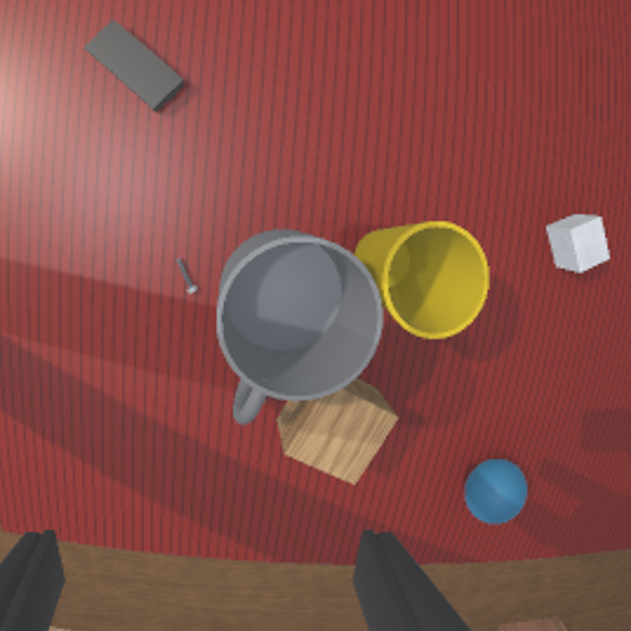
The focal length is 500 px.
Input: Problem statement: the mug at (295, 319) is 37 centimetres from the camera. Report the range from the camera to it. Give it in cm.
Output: 37 centimetres
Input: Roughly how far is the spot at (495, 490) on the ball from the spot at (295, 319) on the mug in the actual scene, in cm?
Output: roughly 22 centimetres
